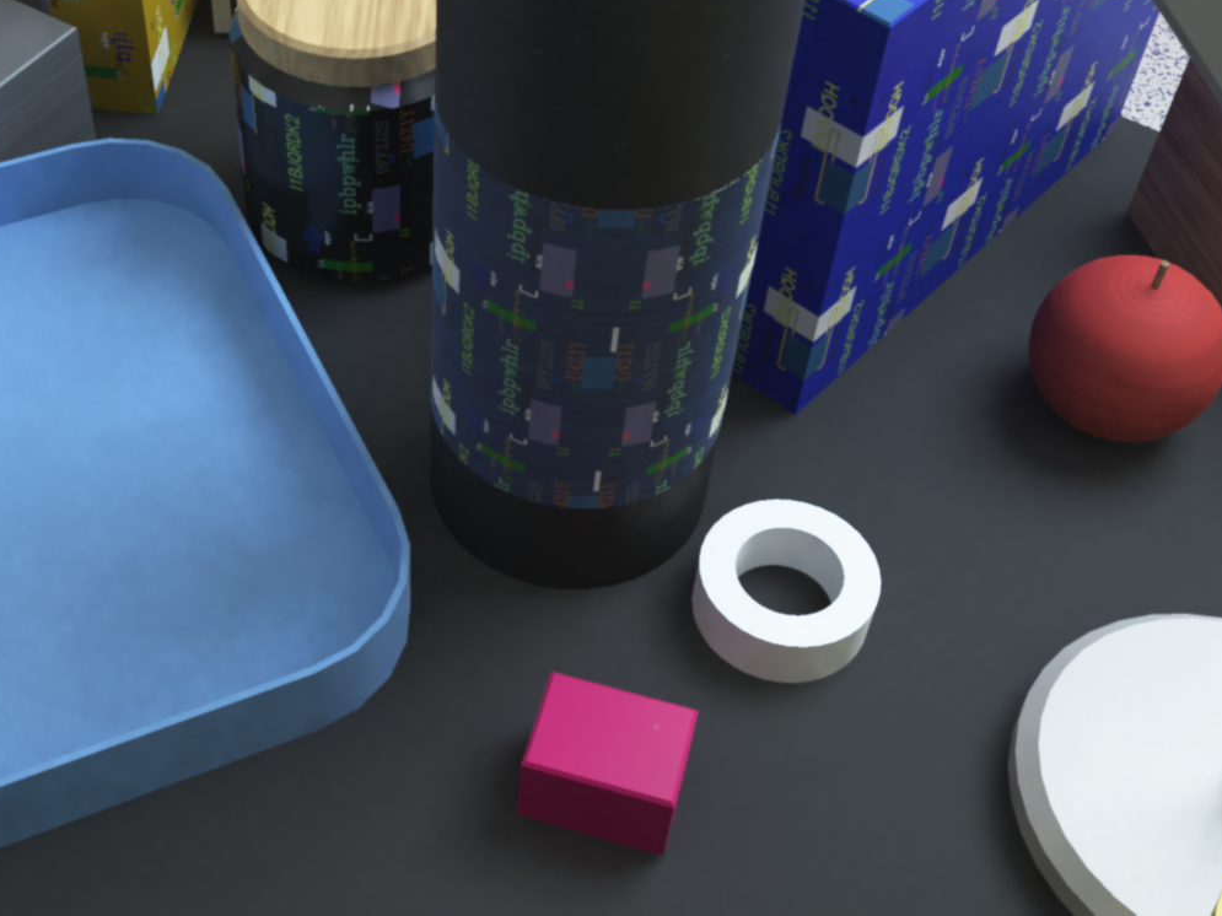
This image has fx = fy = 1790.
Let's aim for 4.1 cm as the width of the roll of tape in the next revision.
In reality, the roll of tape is 5.1 cm wide.
